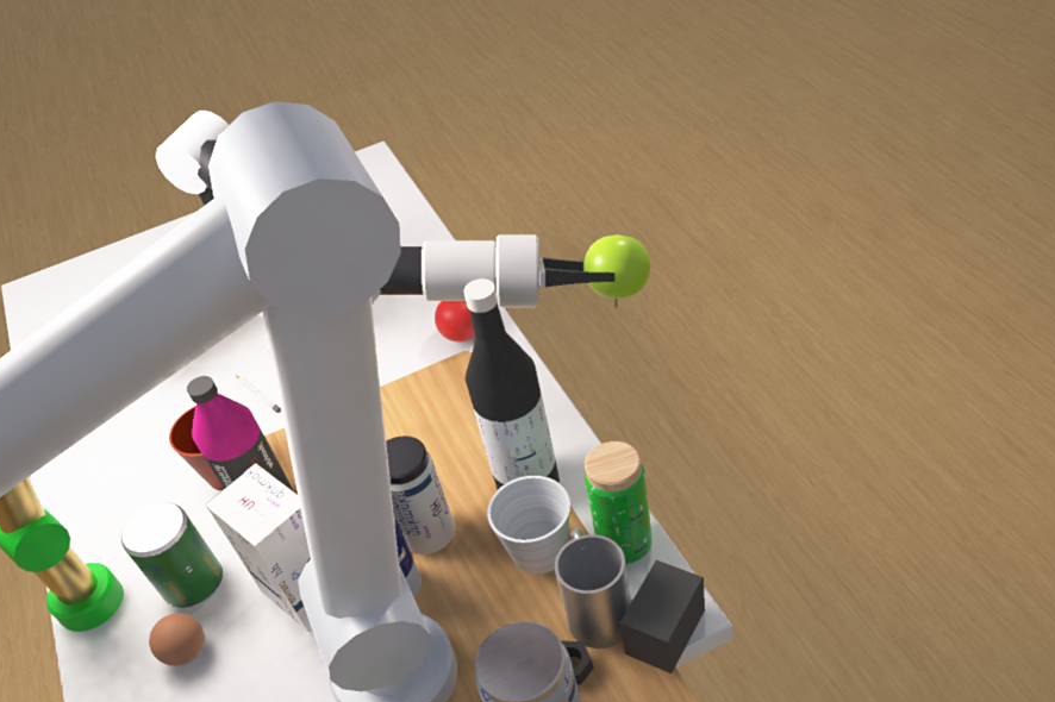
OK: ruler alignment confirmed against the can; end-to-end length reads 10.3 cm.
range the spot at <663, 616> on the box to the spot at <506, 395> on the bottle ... 22.8 cm
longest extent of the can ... 10.3 cm
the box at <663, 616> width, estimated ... 5.7 cm
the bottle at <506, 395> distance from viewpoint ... 86.6 cm
